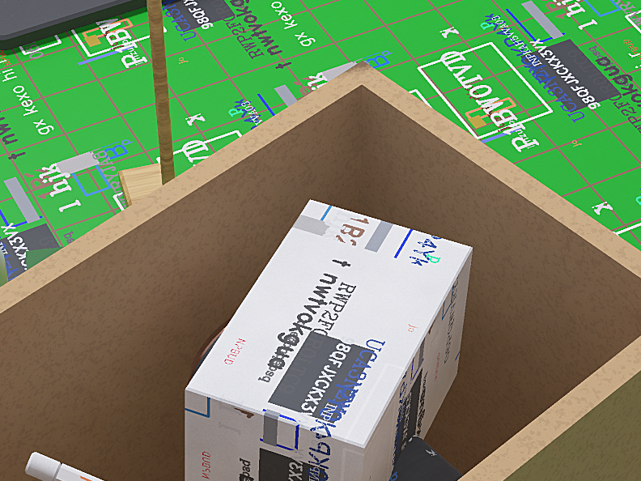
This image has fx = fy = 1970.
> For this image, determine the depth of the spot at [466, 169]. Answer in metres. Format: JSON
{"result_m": 0.831}
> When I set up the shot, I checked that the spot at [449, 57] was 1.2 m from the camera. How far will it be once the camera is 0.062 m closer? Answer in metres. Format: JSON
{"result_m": 1.138}
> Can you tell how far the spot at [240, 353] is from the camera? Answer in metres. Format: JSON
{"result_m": 0.742}
